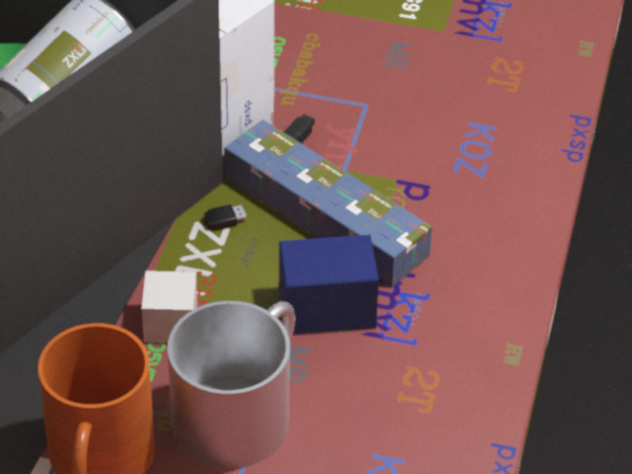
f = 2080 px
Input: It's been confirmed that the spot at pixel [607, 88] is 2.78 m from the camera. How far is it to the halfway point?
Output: 1.39 m
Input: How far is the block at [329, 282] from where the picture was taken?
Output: Approximately 1.6 m
